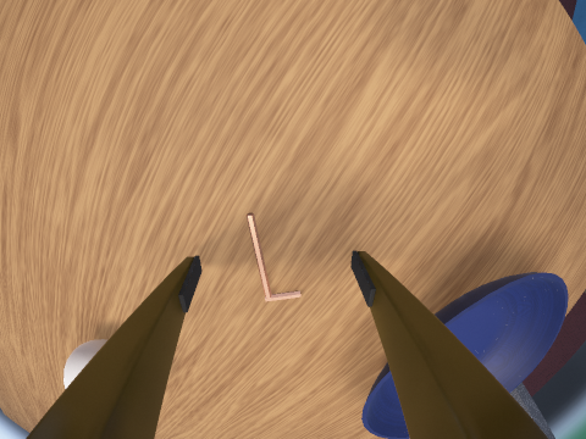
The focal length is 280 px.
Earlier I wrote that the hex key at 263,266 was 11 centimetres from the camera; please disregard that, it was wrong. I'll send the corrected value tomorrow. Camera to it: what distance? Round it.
13 centimetres
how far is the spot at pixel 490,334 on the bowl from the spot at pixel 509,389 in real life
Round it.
6 centimetres
